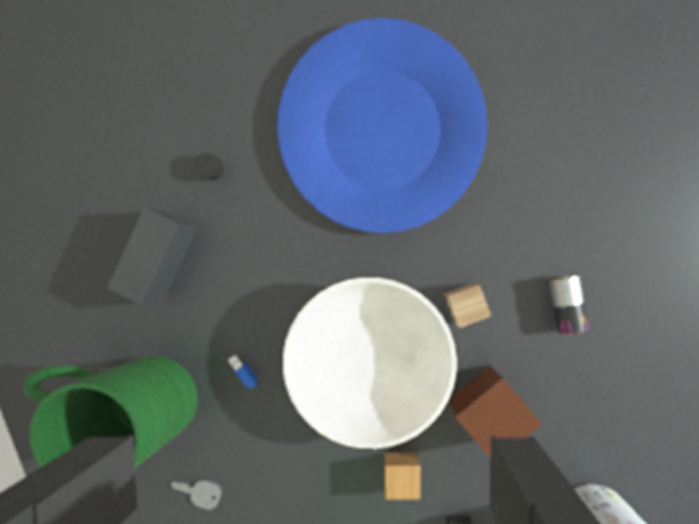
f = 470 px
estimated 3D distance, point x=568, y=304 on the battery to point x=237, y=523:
37.7 cm
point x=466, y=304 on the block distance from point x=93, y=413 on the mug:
34.5 cm
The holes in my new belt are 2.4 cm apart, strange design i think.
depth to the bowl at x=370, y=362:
44.2 cm
